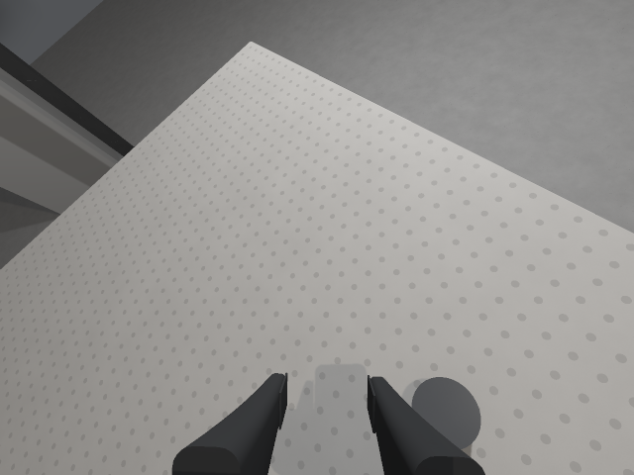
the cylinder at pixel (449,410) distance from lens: 18.9 centimetres
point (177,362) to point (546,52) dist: 144.1 centimetres
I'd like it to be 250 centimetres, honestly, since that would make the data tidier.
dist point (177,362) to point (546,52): 144.1 centimetres
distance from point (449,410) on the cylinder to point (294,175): 28.1 centimetres
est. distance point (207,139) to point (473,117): 96.9 centimetres
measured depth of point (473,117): 106.3 centimetres
